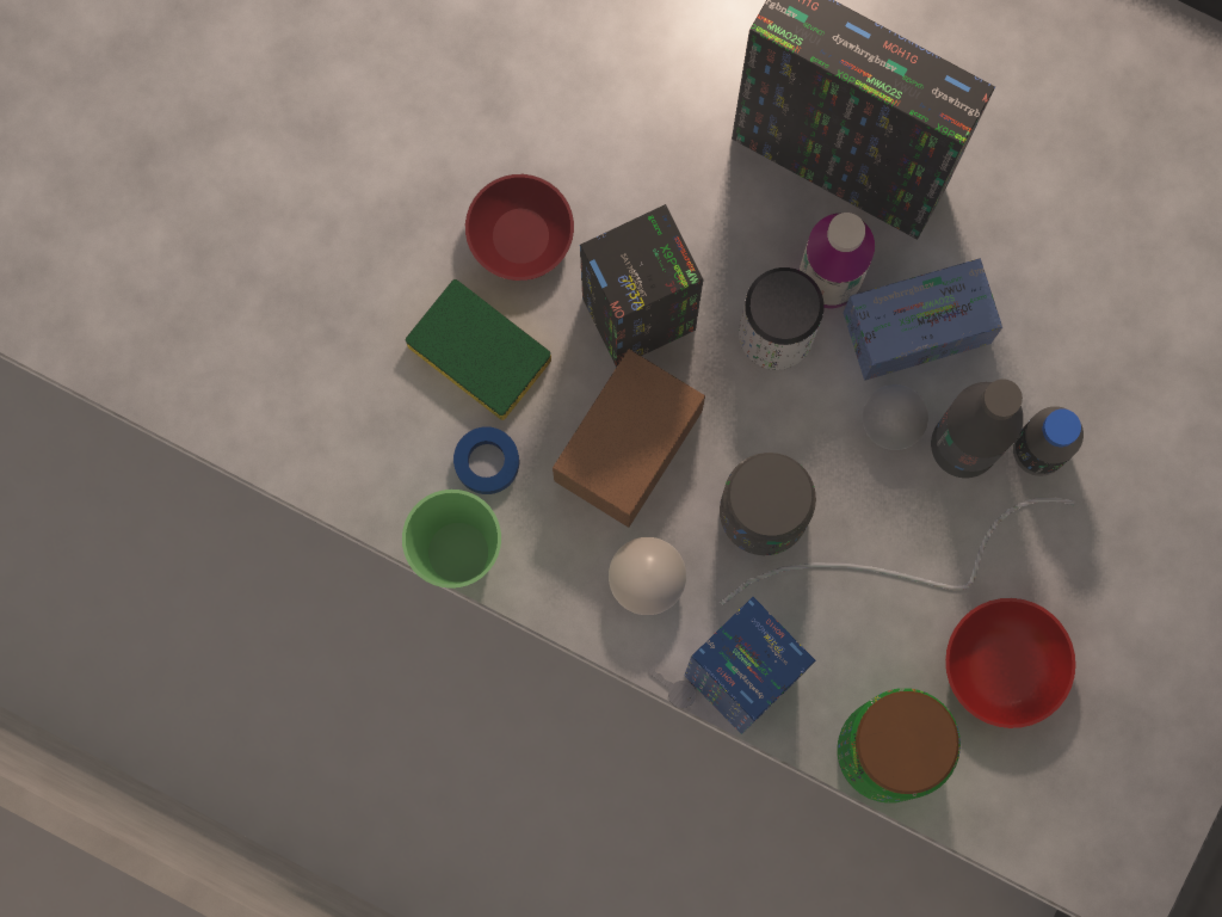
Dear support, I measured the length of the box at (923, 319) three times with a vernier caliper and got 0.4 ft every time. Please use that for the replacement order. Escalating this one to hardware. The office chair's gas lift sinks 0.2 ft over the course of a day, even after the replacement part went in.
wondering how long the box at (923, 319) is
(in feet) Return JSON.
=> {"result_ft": 0.4}
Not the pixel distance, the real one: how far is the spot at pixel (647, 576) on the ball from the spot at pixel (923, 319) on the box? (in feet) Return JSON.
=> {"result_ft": 1}
